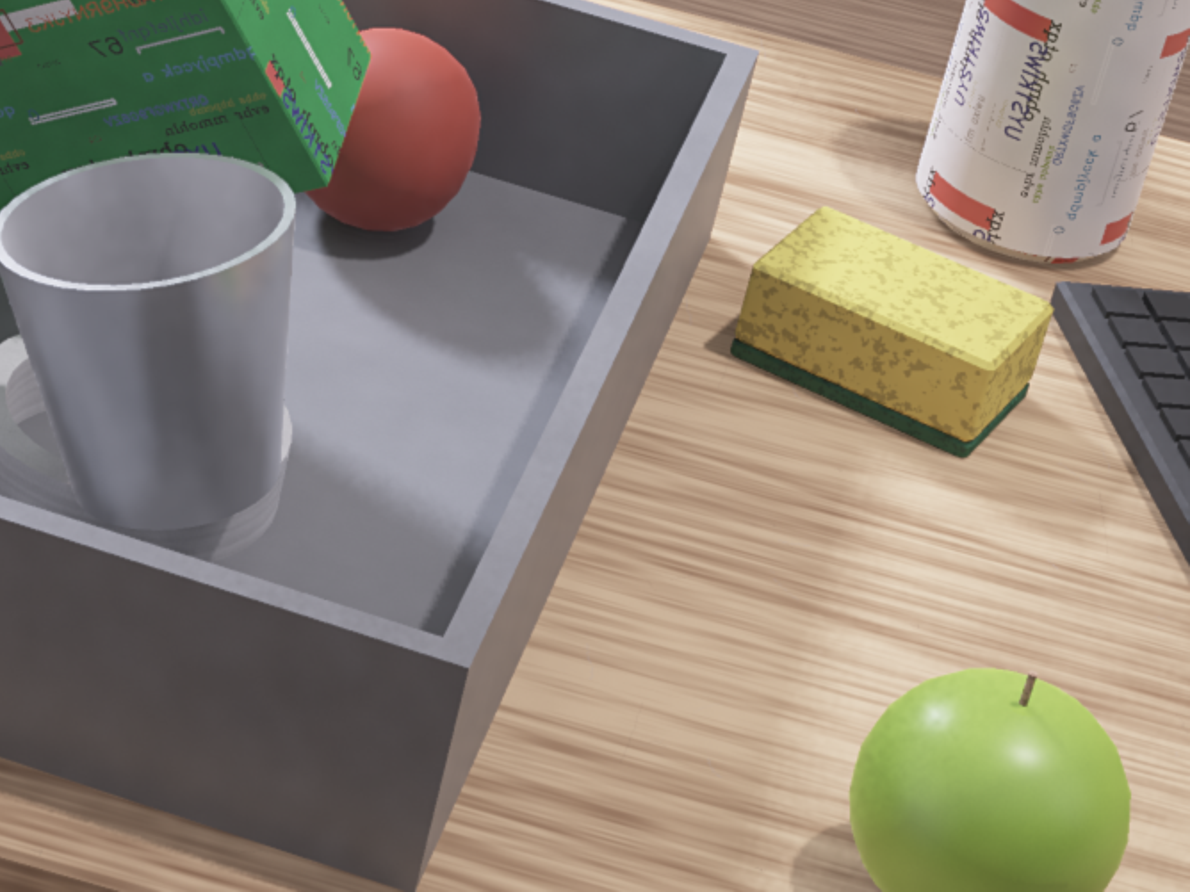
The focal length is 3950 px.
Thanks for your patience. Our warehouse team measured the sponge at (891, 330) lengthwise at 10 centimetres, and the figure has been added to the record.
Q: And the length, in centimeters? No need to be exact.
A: 10 centimetres
